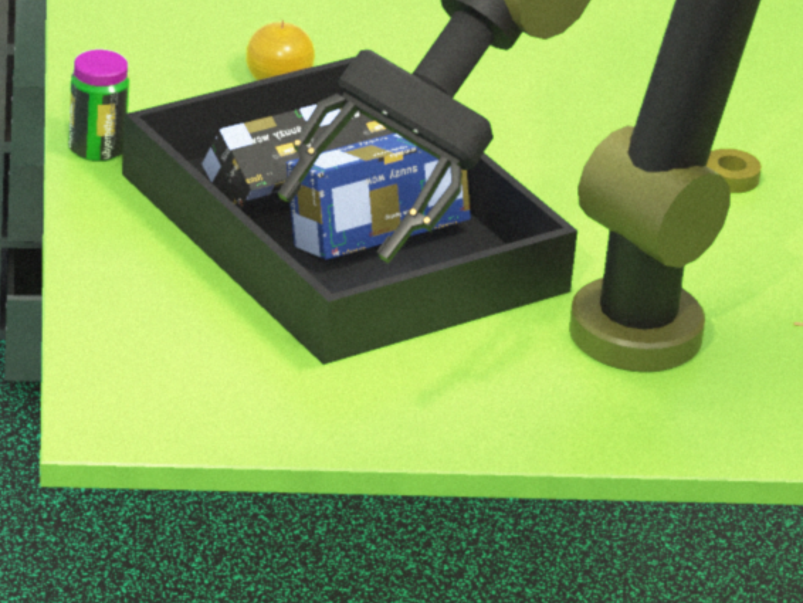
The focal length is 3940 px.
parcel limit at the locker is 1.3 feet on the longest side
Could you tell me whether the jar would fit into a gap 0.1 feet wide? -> no
